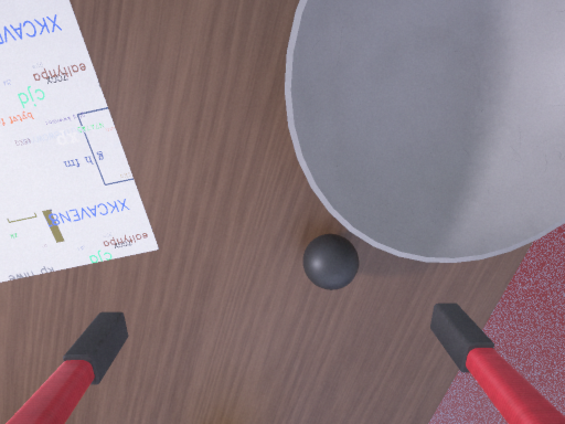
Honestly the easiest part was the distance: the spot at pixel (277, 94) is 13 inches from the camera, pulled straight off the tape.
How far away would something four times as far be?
52 inches.
